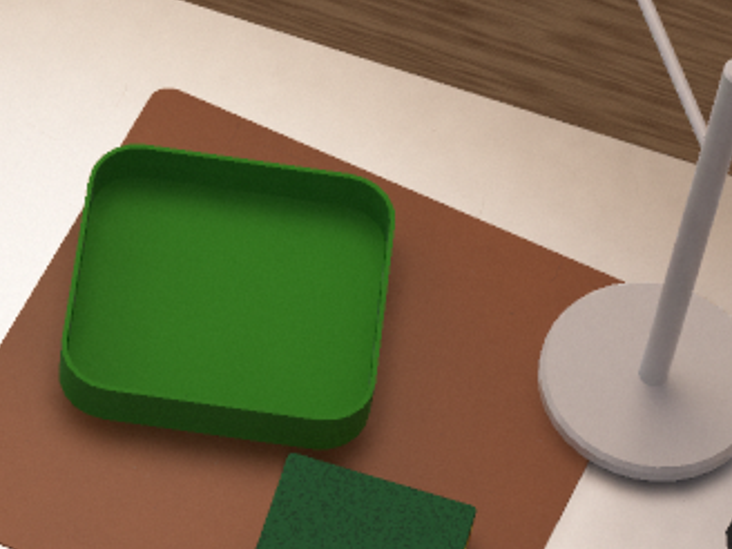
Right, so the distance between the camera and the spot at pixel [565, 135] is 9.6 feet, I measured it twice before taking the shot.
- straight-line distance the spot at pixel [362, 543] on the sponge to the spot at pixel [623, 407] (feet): 0.6
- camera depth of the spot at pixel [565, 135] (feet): 9.6
